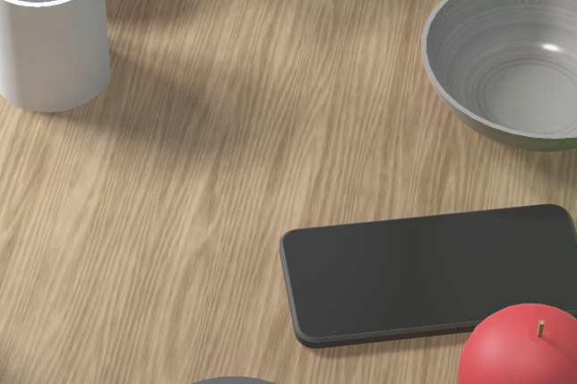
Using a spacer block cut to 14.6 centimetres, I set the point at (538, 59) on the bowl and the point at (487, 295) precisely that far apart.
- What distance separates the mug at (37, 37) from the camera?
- around 82.2 centimetres
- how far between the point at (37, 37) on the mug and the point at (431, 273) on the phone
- around 19.7 centimetres
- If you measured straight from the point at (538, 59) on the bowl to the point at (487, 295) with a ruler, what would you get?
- 14.6 centimetres
